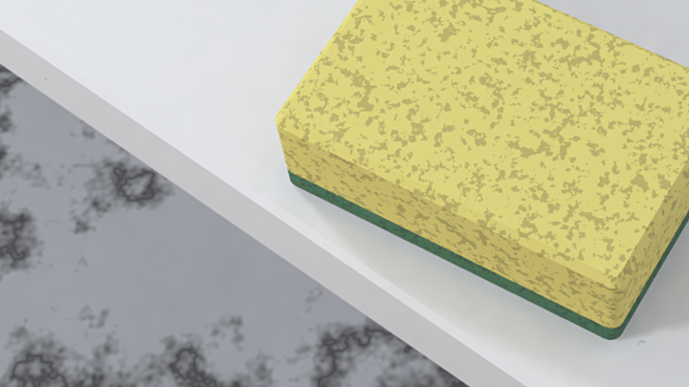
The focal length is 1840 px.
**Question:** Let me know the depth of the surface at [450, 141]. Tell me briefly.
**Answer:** 44.7 cm or so.

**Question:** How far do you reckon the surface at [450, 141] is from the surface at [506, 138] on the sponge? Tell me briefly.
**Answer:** About 1.4 cm.

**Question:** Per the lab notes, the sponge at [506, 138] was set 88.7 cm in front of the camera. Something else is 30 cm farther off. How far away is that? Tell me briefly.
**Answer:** That would be 118.7 cm.

